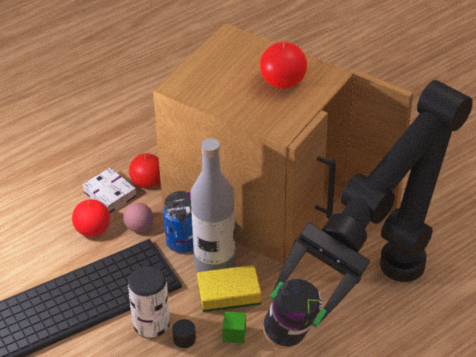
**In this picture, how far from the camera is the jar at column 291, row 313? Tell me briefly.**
Estimated at 1.83 meters.

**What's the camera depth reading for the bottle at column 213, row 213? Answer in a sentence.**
That's 2.04 meters.

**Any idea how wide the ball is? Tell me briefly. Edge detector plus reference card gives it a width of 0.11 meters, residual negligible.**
0.11 meters

